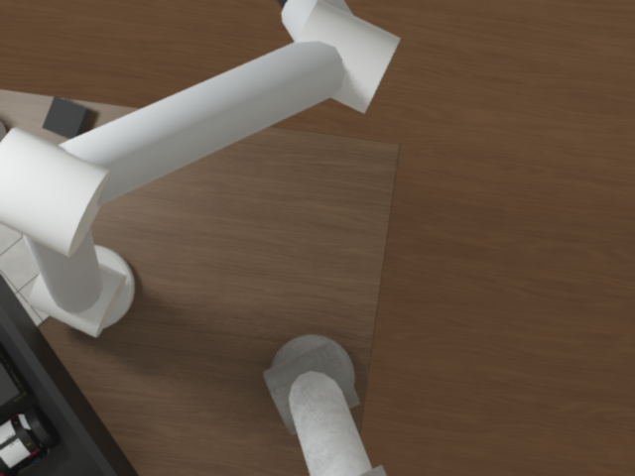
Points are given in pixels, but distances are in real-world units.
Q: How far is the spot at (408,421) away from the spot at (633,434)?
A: 0.41 metres
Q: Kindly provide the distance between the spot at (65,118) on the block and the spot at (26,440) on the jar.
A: 0.39 metres
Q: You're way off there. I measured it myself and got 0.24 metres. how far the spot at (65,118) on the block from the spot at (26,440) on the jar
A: 0.24 metres
